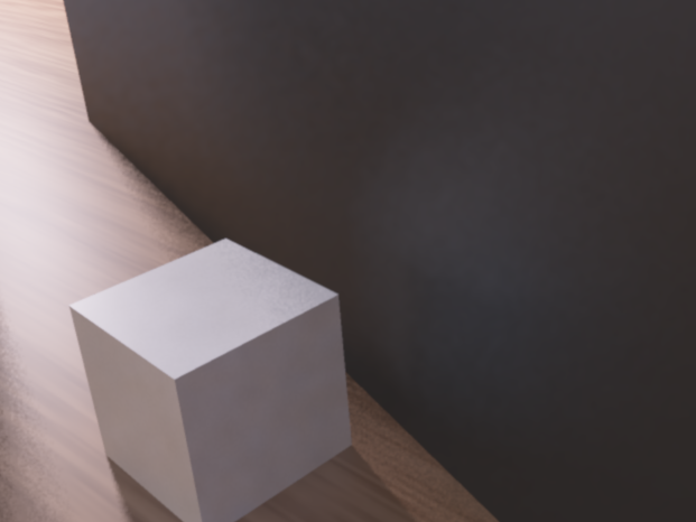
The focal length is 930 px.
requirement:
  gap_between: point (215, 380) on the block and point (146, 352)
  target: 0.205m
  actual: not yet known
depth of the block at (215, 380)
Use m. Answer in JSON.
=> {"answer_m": 0.223}
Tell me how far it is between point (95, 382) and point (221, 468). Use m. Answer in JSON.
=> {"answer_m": 0.046}
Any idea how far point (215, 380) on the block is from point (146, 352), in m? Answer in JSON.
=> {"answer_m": 0.018}
